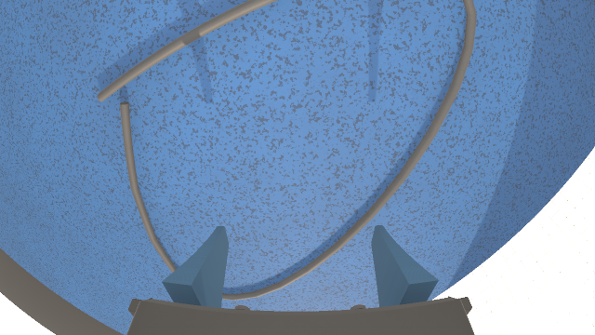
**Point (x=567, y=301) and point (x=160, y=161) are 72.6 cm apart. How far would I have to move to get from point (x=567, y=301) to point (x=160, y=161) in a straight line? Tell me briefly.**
A straight line from point (x=567, y=301) to point (x=160, y=161) would be 72.6 cm long.

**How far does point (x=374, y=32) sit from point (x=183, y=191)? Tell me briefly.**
The distance from point (x=183, y=191) to point (x=374, y=32) is 15.5 cm.

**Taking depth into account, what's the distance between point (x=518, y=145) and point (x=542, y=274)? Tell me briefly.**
A string stretched from point (x=518, y=145) to point (x=542, y=274) would measure 53 cm.

